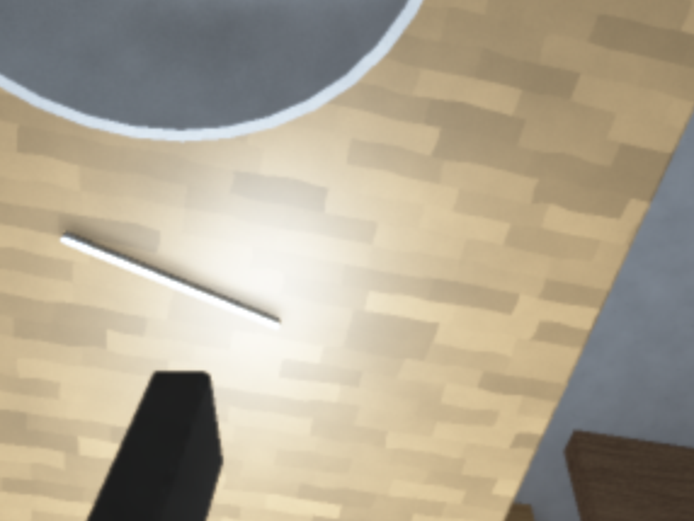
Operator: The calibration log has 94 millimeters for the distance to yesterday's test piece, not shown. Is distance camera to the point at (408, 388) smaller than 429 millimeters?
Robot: yep
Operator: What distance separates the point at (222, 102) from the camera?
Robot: ~212 millimeters
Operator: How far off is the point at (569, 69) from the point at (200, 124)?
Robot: ~108 millimeters
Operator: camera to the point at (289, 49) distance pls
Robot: ~212 millimeters
